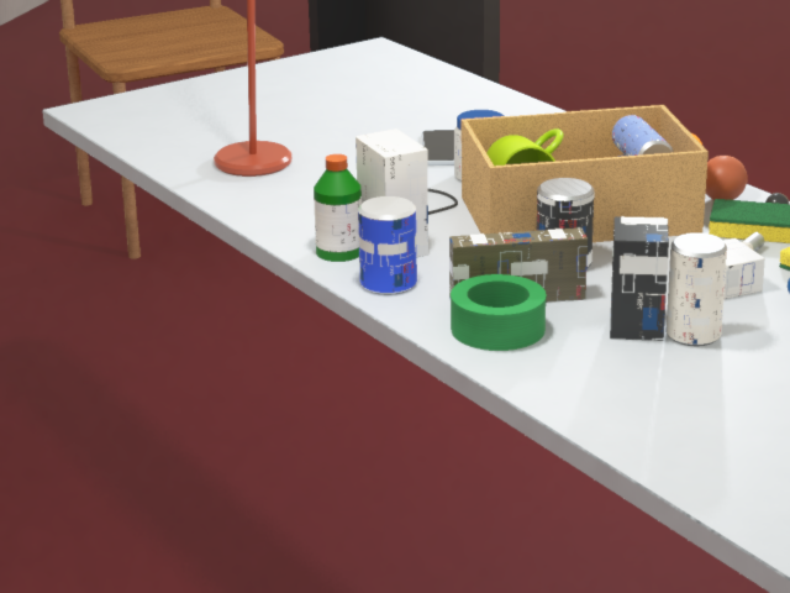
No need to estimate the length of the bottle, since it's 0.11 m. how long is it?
0.11 m
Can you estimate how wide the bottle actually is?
0.04 m
